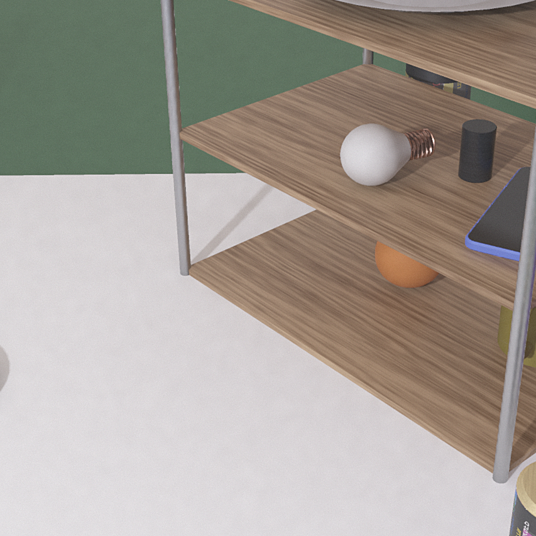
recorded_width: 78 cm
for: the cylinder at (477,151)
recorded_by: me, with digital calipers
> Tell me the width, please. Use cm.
Roughly 3 cm. The 78 cm figure must have the wrong number or unit.
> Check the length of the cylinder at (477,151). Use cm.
About 5.5 cm
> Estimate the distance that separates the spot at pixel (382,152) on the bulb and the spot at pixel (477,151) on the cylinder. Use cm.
About 8.7 cm
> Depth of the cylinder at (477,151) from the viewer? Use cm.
About 93.4 cm
